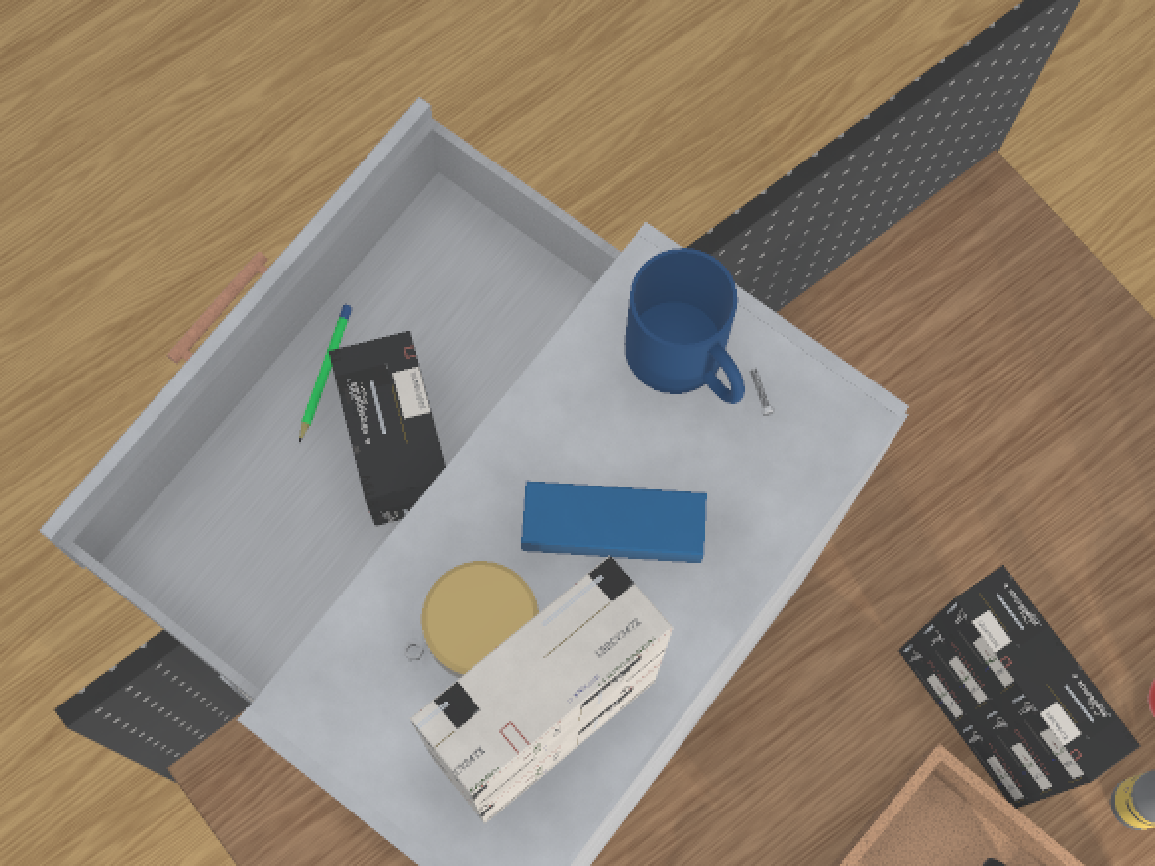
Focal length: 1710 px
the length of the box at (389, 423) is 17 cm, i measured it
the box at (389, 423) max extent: 17 cm
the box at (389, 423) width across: 8 cm
